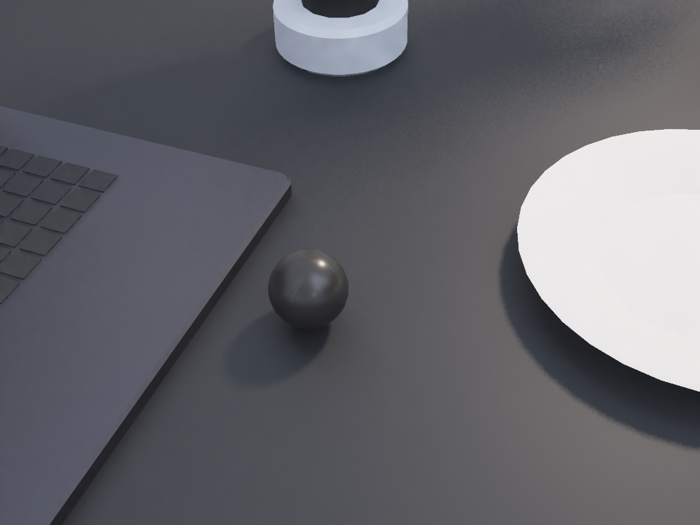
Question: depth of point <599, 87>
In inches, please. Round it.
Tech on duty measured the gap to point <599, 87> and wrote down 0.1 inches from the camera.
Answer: I think there's been a mix-up: it looks like 26 inches, not 0.1 inches.

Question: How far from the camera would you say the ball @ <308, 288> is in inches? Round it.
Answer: 19 inches

